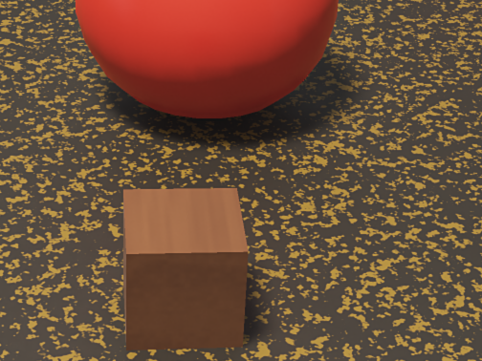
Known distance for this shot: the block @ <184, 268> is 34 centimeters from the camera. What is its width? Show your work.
Distance from the camera: about 34.0 cm, as given
Edge pixels: (123, 269), (246, 268)
Size in pixels = sqrt((246 - 123)^2 + (269 - 268)^2) = 123 px
Focal length: about 1370 px
Actual size = distance from the camera * size in pixels / focal length = 34.0 * 123 / 1370 = 3.1 cm
